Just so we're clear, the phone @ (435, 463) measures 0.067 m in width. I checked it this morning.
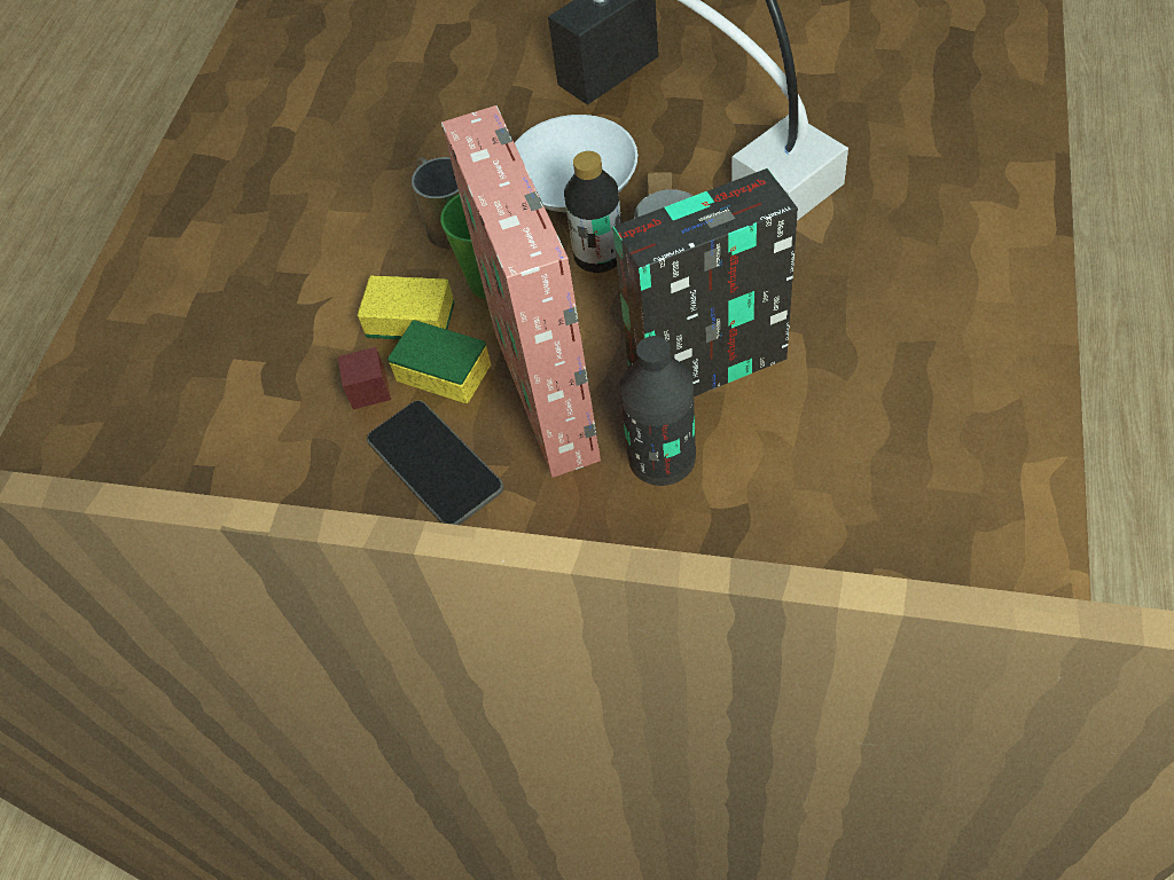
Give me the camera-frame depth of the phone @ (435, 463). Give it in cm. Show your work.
Actual size = 6.7 cm (as stated)
Opposite edges: (408, 487), (460, 439)
Size in pixels = sqrt((460 - 408)^2 + (487 - 439)^2) = 71 px
Focal length: about 1180 px
Depth = focal length * actual size / size in pixels = 1180 * 6.7 / 71 = 111.4 cm
